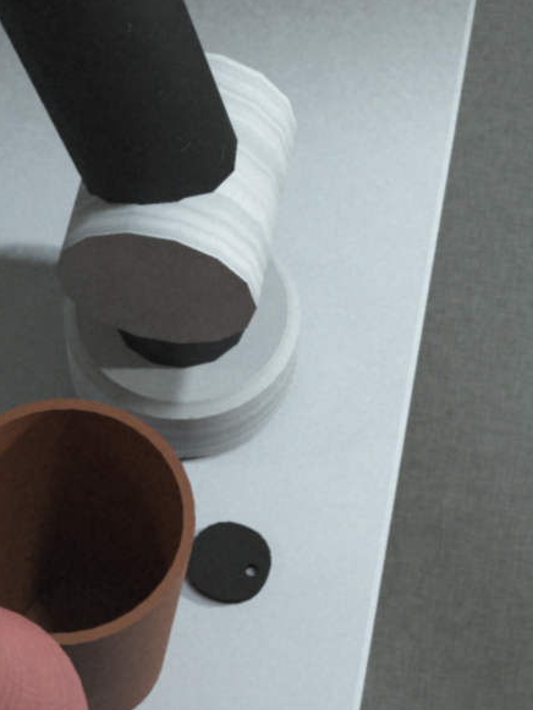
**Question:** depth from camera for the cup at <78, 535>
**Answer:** 53.7 centimeters

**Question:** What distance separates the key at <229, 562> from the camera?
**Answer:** 56.5 centimeters

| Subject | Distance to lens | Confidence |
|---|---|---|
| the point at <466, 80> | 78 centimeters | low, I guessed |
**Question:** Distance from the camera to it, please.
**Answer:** 161.6 centimeters

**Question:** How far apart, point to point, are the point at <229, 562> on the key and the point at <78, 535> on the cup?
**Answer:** 5.3 centimeters

